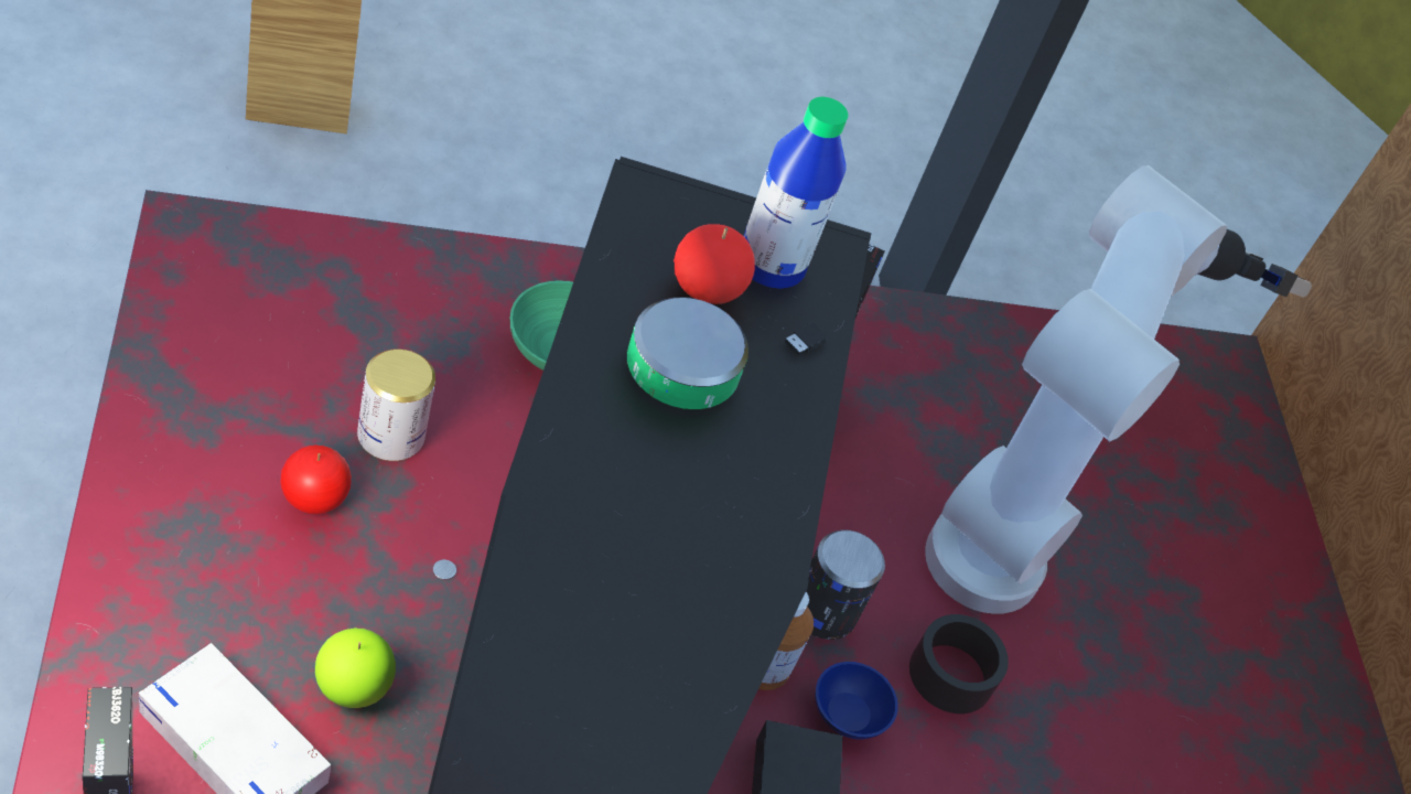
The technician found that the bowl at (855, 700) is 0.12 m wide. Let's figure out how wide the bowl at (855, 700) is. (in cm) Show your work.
True size ≈ 12.0 cm (from the question)
No estimate is needed, so the answer is 12.0 cm.
